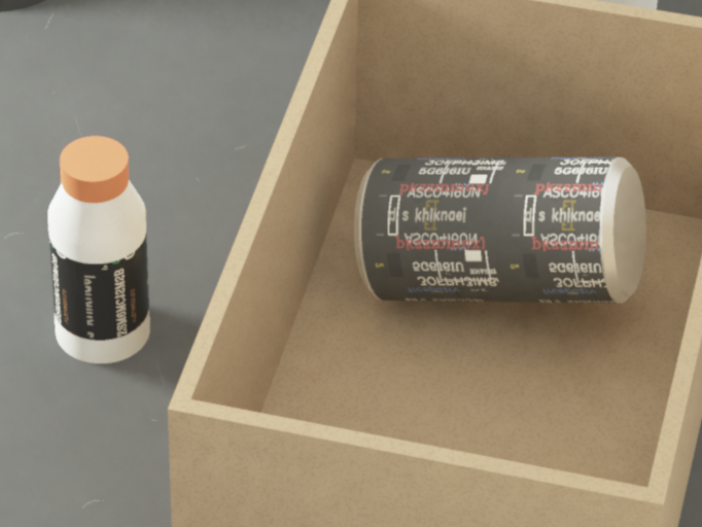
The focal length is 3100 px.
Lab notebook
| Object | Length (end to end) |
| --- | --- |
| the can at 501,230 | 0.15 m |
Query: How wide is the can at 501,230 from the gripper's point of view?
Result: around 0.07 m
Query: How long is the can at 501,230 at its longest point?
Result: 0.15 m
